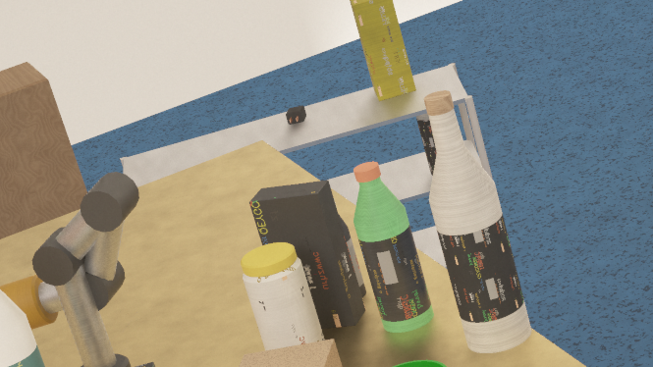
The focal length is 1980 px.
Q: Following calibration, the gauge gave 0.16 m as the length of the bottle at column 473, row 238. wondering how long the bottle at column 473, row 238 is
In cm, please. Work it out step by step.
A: True size ≈ 16.0 cm (from the question)
There's nothing to calculate: the length is 16.0 cm.
